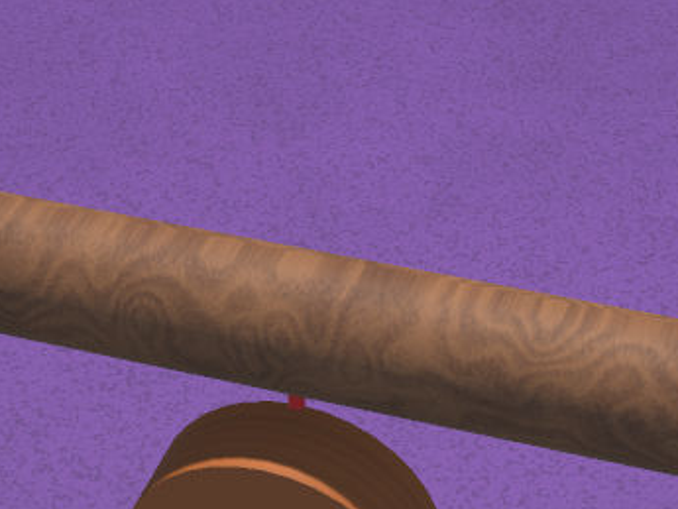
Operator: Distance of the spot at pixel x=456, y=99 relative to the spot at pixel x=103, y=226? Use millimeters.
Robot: 426 mm
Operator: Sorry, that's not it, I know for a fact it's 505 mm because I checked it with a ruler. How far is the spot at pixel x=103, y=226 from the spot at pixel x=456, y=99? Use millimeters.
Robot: 505 mm
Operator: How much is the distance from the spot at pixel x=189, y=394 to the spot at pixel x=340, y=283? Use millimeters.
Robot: 334 mm
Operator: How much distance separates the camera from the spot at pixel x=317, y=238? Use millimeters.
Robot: 803 mm
